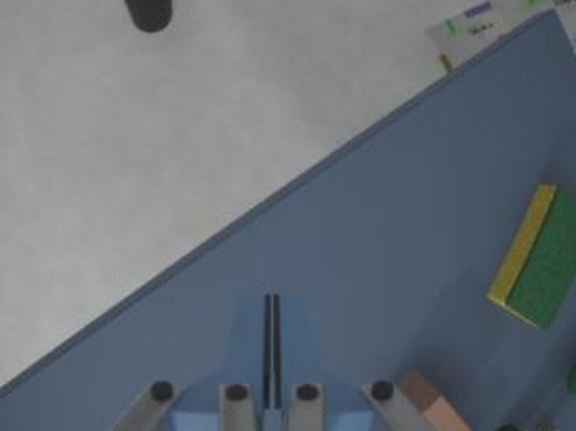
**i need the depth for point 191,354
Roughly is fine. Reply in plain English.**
The scene depth at point 191,354 is 27 centimeters.

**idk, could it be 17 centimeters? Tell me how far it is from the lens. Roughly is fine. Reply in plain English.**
The camera sees point 191,354 at a depth of 27 centimeters.

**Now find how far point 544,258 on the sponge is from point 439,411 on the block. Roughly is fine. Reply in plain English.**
In the real scene, point 439,411 on the block and point 544,258 on the sponge are separated by 15 centimeters, point to point.

